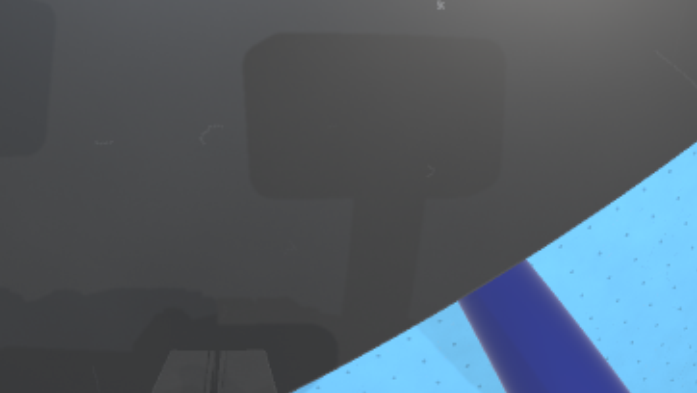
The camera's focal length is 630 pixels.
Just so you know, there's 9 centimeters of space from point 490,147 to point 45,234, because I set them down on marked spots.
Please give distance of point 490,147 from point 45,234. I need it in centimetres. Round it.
9 centimeters
